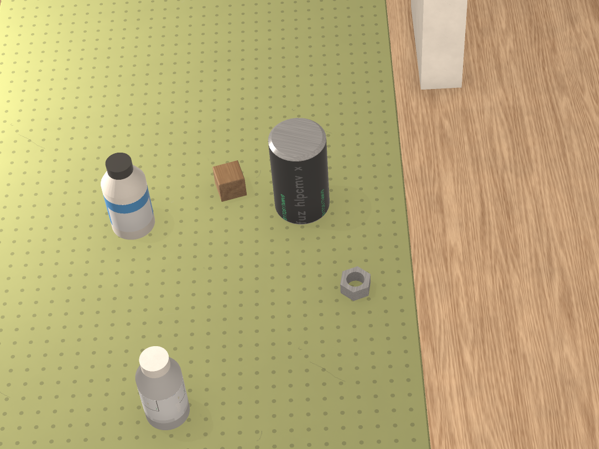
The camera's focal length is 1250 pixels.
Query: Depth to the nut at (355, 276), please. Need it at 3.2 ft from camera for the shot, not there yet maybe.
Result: 4.7 ft
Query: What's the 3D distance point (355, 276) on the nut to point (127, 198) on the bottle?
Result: 0.9 ft
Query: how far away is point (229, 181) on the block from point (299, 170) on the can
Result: 0.4 ft
